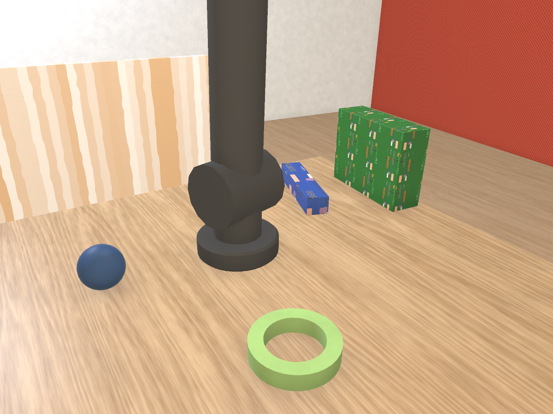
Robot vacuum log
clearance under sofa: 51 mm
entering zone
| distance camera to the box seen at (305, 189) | 909 mm. |
